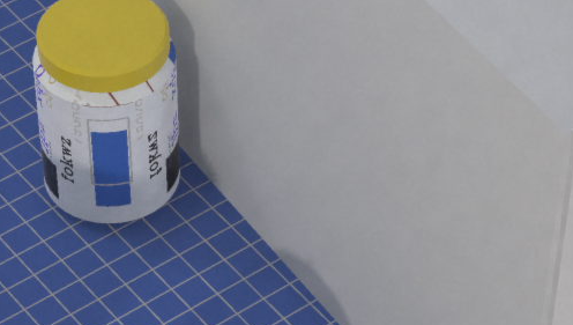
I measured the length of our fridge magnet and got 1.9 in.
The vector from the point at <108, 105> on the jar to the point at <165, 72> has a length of 1.5 in.
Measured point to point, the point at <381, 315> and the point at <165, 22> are 7.5 in apart.
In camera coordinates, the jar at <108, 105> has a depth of 46.5 in.
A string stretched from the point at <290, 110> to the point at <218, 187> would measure 5.3 in.
